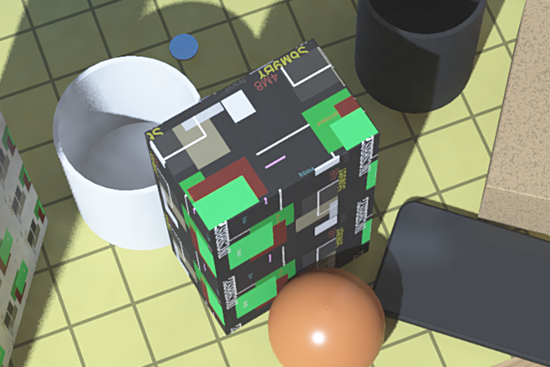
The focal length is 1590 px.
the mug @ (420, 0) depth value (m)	0.996
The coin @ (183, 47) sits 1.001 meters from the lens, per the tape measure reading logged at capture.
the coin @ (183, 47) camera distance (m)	1.001
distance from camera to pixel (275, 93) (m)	0.797
